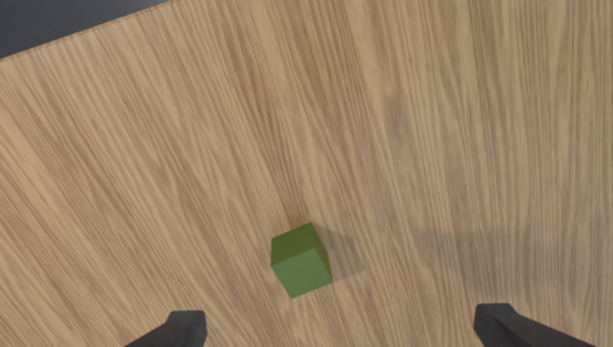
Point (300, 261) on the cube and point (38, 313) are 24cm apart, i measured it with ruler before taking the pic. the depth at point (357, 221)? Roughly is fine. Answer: roughly 31cm
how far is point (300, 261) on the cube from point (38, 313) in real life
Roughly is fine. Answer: 24cm
